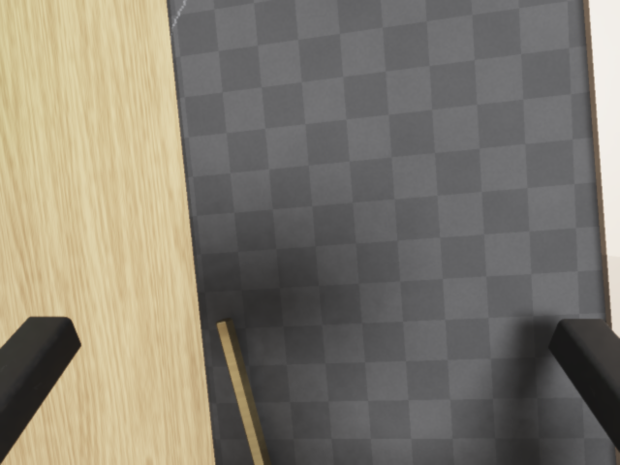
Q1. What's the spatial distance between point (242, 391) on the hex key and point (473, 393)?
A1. Roughly 62 millimetres in a straight line.

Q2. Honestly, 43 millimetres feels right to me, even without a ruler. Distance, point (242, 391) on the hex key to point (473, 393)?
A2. 62 millimetres or so.

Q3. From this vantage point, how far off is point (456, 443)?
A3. The depth is 107 millimetres.

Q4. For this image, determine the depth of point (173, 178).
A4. Depth: 1035 millimetres.

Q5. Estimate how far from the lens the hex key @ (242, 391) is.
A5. Depth: 109 millimetres.

